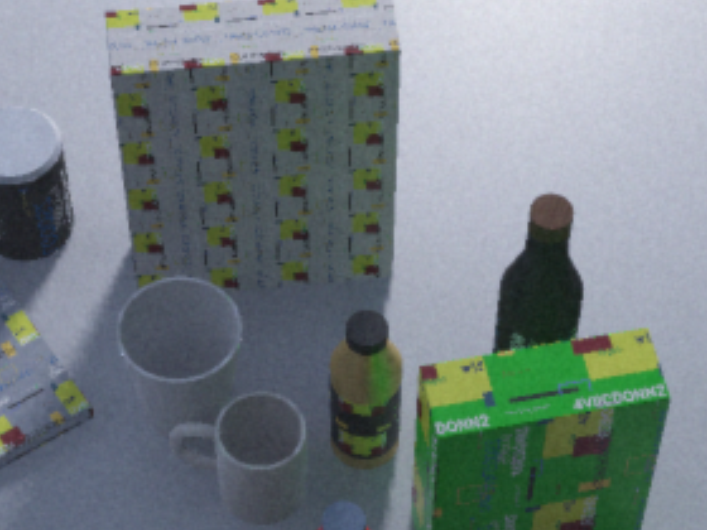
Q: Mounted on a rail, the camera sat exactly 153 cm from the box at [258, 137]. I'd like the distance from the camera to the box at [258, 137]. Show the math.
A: Depth ≈ 153.0 cm, as given
No estimate is needed, so the answer is 153.0 cm.
